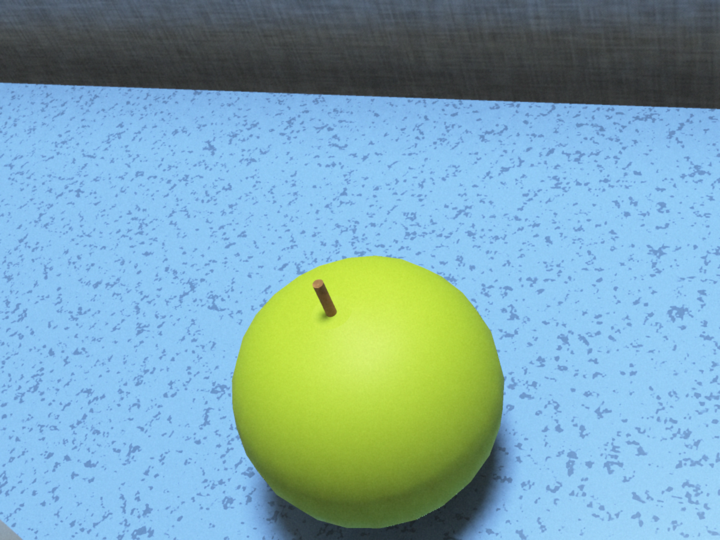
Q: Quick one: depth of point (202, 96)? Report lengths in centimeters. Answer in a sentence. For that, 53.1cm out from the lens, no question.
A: The distance between the lens and point (202, 96) is 53.1cm.
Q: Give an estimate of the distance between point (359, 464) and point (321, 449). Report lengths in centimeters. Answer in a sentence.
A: The segment joining point (359, 464) and point (321, 449) has a length of 1.2cm.
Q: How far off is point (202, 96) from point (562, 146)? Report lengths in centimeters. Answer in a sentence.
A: The straight-line distance between point (562, 146) and point (202, 96) is 20.2cm.
